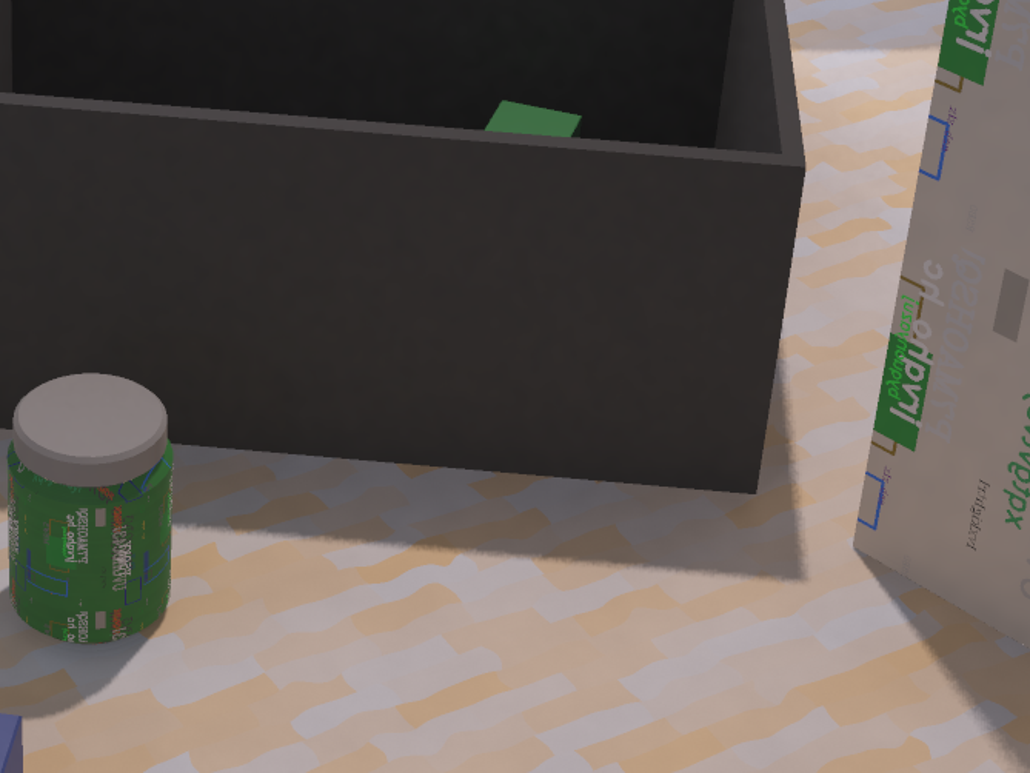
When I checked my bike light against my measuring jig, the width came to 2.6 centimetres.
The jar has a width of 6.6 centimetres.
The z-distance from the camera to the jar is 109.3 centimetres.
